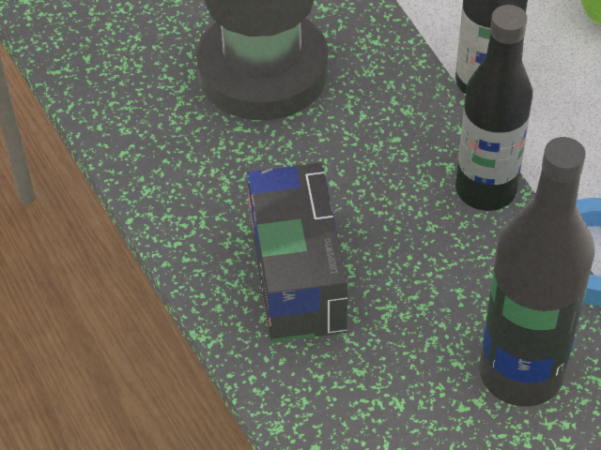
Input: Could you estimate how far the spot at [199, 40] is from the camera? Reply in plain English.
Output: The depth of the spot at [199, 40] is 154.5 cm.
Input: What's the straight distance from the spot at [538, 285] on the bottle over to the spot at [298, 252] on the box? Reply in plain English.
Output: The straight-line distance between the spot at [538, 285] on the bottle and the spot at [298, 252] on the box is 24.2 cm.
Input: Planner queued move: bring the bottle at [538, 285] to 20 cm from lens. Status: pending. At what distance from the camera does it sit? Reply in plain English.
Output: Seen from the camera, the bottle at [538, 285] lies at a depth of 117 cm.
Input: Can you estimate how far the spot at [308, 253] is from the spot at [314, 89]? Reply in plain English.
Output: A string stretched from the spot at [314, 89] to the spot at [308, 253] would measure 25.4 cm.
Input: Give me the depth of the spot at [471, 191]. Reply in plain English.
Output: In camera coordinates, the spot at [471, 191] has a depth of 143.2 cm.
